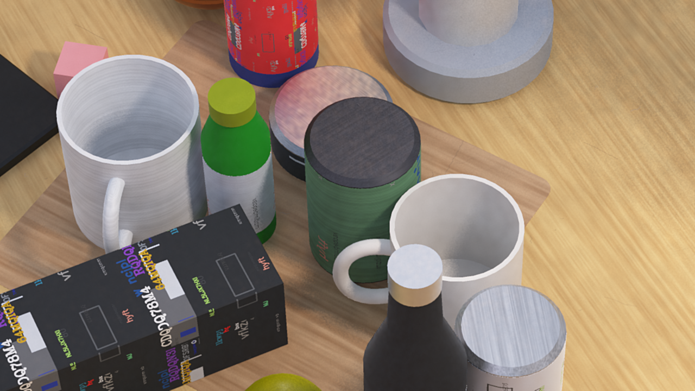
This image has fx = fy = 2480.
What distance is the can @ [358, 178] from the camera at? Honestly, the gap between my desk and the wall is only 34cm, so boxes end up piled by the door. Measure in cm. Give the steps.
True size ≈ 7.3 cm
Endpoints: (306, 188), (420, 181)
Size in pixels = sqrt((420 - 306)^2 + (188 - 181)^2) = 114 px
Distance = focal length * true size / size in pixels = 2480 * 7.3 / 114 = 158.8 cm
